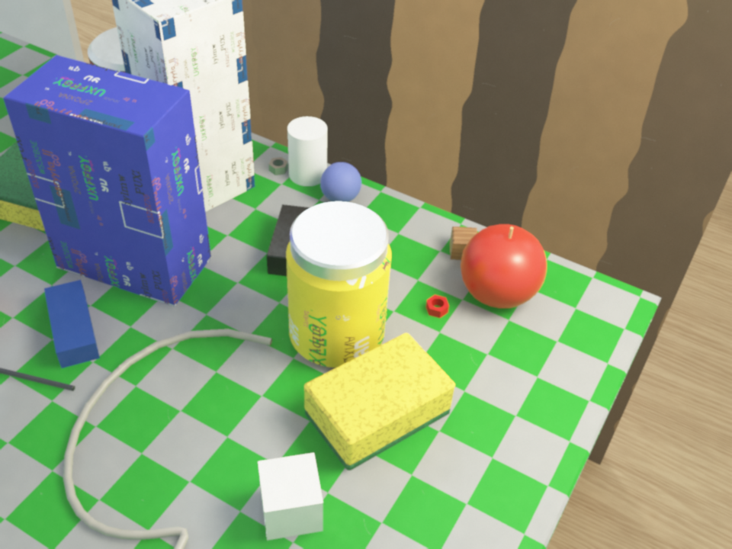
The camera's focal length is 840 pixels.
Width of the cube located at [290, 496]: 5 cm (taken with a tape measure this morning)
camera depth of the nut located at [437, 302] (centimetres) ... 94
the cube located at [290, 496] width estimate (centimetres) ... 5
